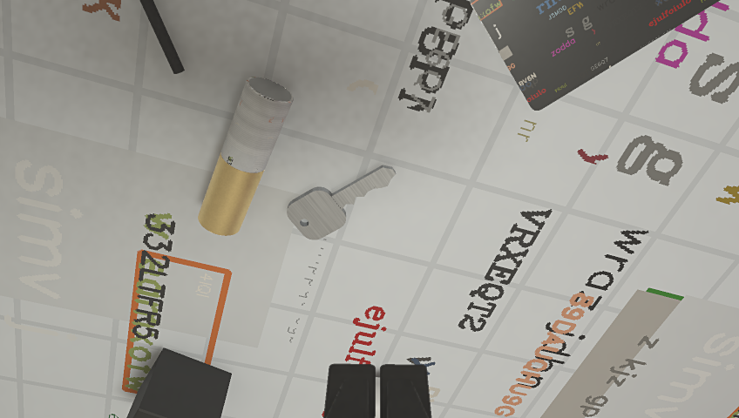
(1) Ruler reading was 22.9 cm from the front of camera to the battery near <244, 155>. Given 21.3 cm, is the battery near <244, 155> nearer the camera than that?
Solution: nope
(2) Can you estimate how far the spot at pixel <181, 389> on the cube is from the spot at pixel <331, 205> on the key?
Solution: I get 14.2 cm.
